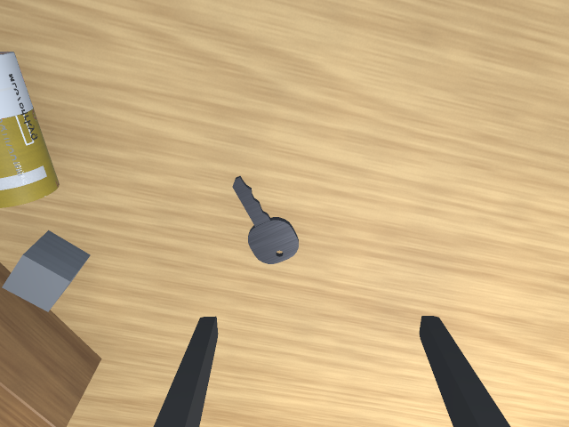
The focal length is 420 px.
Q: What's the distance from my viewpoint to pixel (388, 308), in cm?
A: Approximately 25.1 cm.
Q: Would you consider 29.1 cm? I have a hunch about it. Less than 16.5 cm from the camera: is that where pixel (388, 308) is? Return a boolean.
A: False
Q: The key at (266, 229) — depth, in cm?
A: Approximately 22.3 cm.
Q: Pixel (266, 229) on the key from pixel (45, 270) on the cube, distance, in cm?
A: Approximately 11.1 cm.
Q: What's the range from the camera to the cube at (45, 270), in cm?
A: Approximately 20.9 cm.
